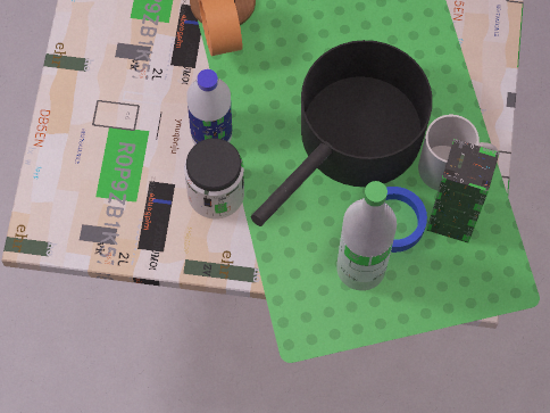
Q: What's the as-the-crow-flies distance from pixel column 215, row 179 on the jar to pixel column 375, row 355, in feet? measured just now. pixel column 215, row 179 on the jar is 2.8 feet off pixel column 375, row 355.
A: 2.8 feet
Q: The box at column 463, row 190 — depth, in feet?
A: Around 6.9 feet
